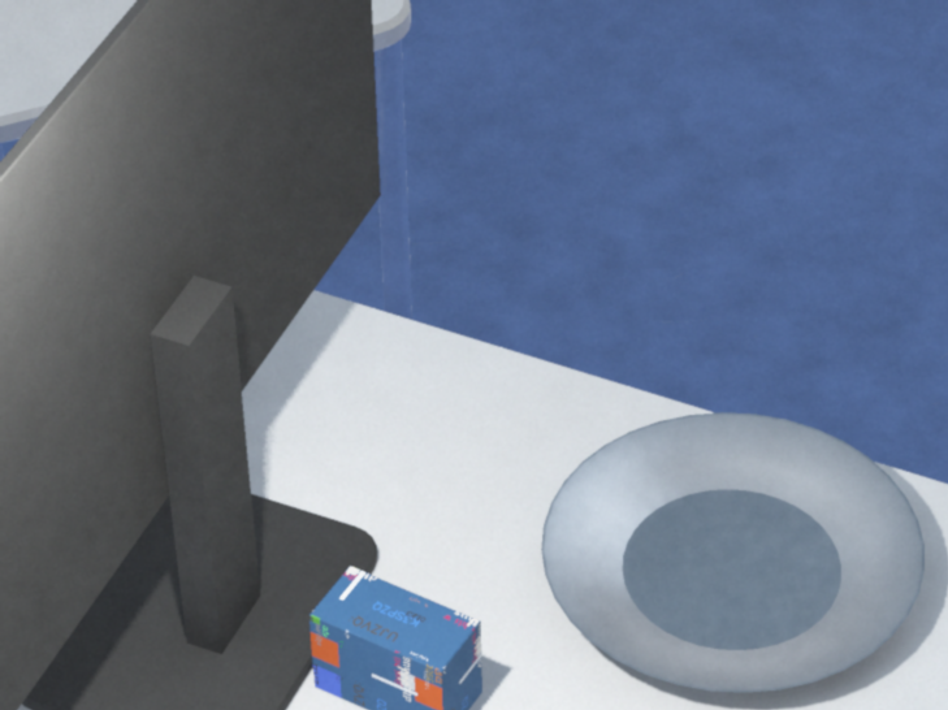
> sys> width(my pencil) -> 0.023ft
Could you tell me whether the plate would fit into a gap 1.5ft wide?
yes
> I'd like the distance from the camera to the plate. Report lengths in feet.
7ft
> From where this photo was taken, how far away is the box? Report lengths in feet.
6.5ft
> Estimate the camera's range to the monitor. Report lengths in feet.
6.2ft
